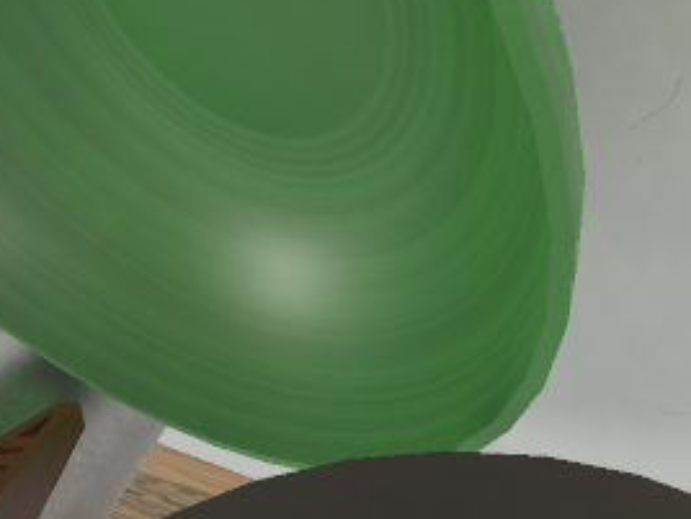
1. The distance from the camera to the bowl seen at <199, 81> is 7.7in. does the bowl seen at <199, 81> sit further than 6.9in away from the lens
yes
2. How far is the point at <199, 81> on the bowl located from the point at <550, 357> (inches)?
4.7in
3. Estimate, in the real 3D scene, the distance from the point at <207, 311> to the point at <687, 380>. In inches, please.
4.8in
